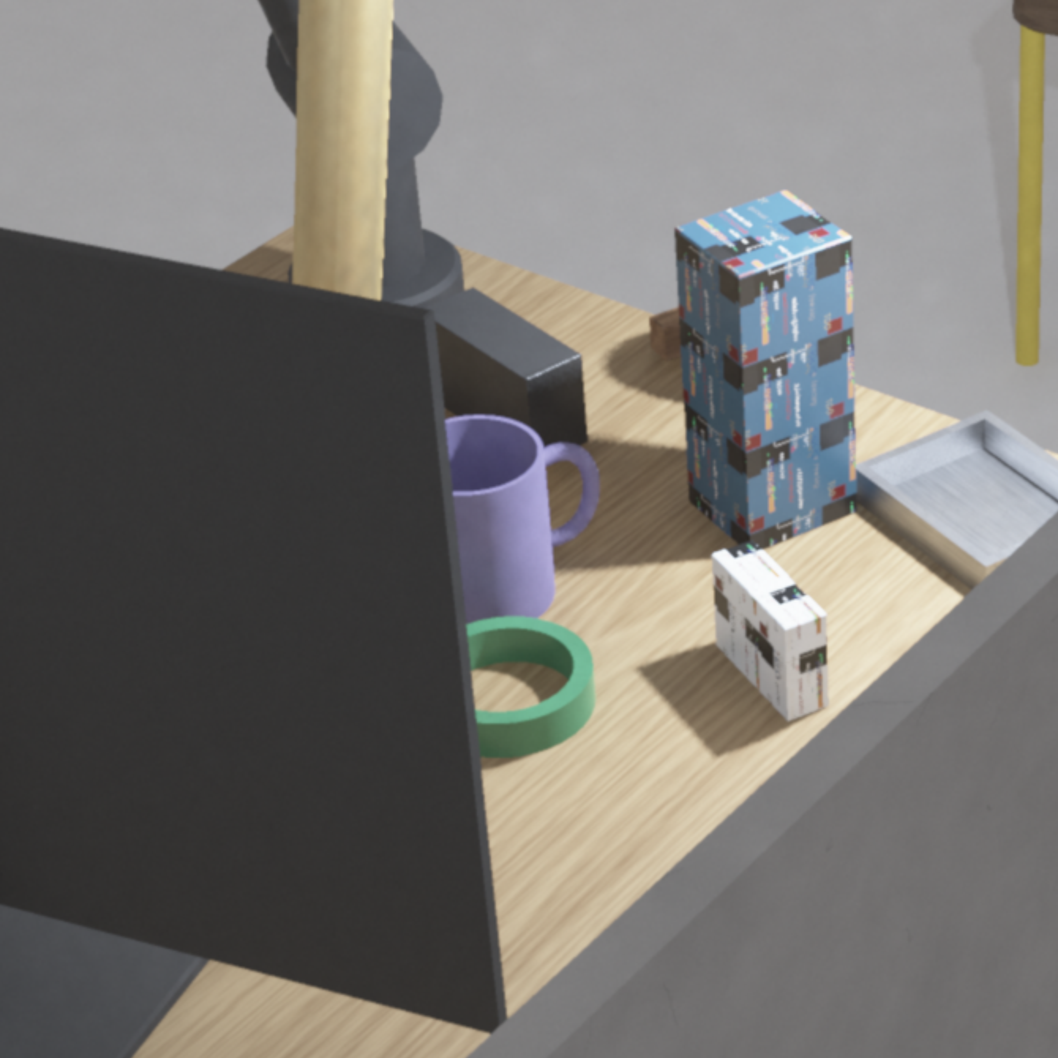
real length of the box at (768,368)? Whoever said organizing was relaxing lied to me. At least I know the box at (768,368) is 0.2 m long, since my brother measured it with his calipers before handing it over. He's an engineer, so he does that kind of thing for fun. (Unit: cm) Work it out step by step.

Physical size: about 20.0 cm (as stated)
No estimate is needed, so the answer is 20.0 cm.
